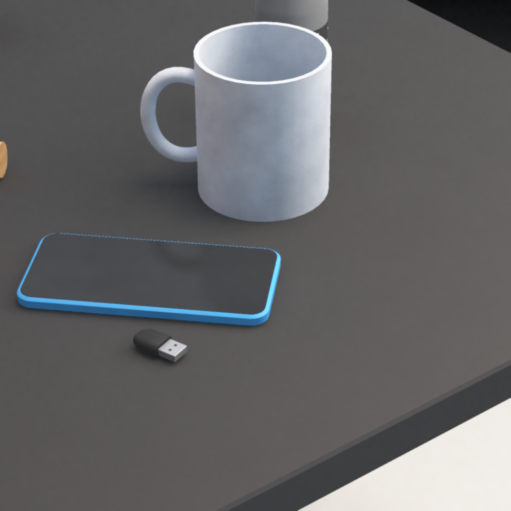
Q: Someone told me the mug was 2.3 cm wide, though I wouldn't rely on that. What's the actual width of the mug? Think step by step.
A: Depth ≈ 101.3 cm
Edges: (141, 119), (329, 123)
Size in pixels = √((329 − 141)² + (123 − 119)²) = 188 px
Focal length ≈ 1550 px
Physical size = depth × size in pixels / focal length = 101.3 × 188 / 1550 = 12.3 cm
